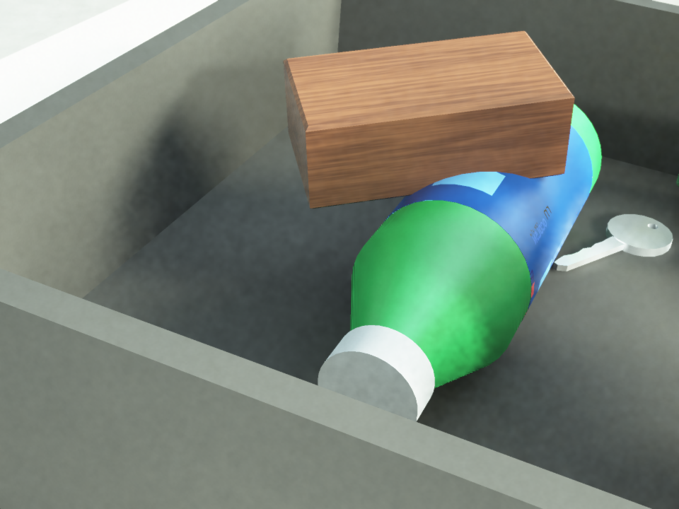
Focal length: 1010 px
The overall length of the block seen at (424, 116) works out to 95 millimeters.
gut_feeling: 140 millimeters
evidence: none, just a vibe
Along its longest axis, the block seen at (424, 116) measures 95 millimeters.
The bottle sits 291 millimeters from the camera.
